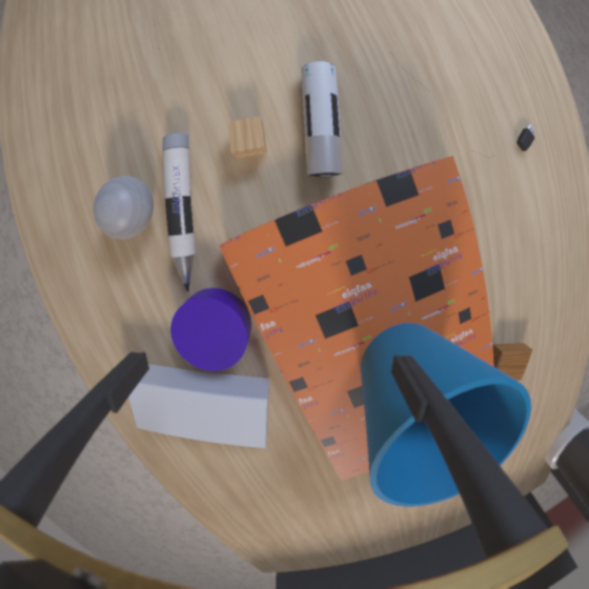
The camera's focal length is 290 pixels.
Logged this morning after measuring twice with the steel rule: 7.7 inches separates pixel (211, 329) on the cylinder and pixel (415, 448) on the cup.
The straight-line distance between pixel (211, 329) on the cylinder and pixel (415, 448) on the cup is 7.7 inches.
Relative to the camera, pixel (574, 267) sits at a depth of 9.9 inches.
